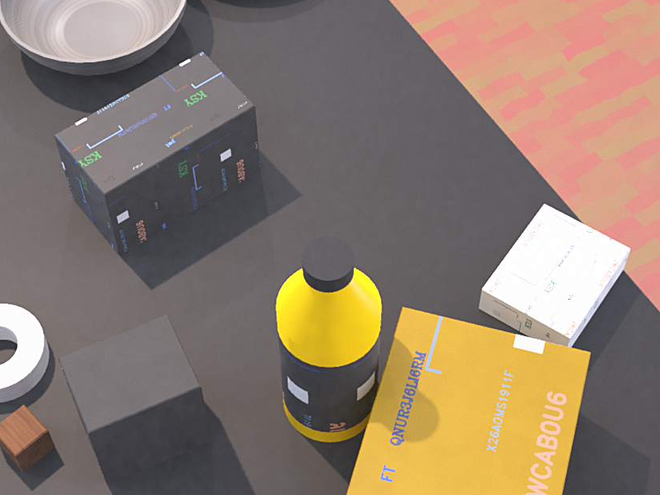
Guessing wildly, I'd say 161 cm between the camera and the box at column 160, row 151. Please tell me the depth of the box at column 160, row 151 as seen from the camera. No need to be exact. 91 cm
